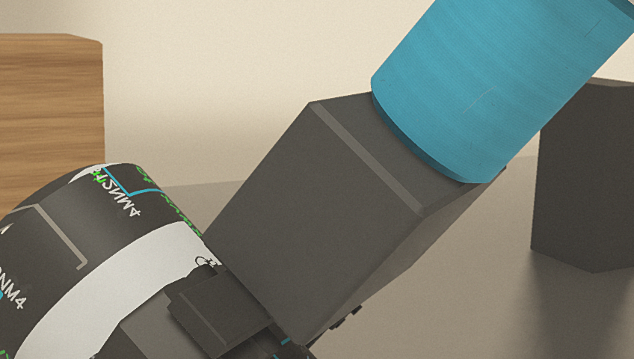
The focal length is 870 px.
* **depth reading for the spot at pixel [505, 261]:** 334 cm
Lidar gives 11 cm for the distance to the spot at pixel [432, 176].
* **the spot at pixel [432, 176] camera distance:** 11 cm
